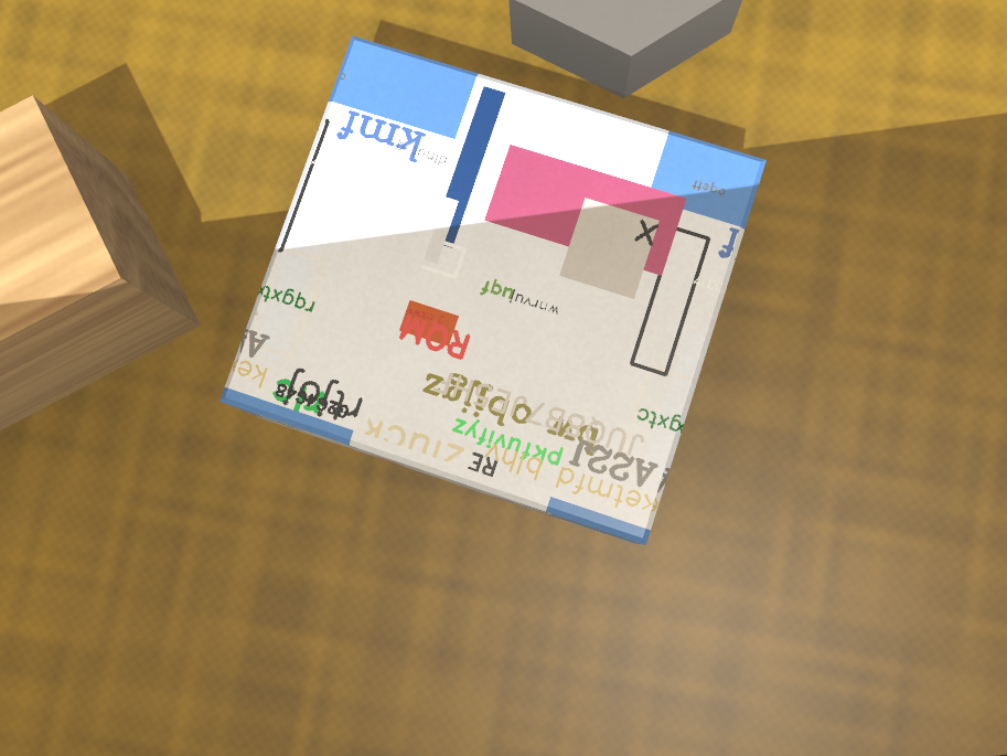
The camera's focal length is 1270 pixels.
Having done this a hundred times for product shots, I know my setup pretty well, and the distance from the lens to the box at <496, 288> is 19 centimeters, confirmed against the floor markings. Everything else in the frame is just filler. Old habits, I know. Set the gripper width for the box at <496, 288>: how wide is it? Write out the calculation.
Distance from the camera ~ 19.0 cm (your figure)
Opposite edges: (284, 222), (704, 353)
Span in pixels = sqrt((704 - 284)**2 + (353 - 222)**2) = 440 px
Actual span = distance from the camera * span in pixels / focal length = 19.0 * 440 / 1270 = 6.6 cm
